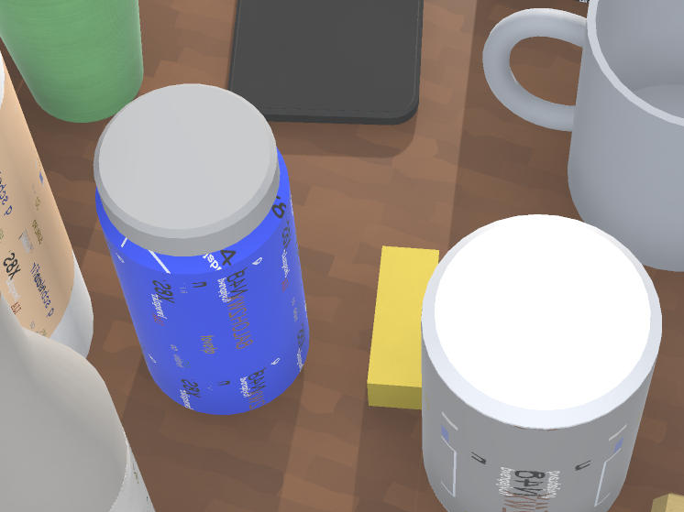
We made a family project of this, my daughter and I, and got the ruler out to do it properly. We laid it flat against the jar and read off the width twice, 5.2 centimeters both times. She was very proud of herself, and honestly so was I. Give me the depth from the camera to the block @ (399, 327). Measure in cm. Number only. 55.6
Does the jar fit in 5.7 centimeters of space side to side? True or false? true
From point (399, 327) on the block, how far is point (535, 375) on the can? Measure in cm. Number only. 10.4
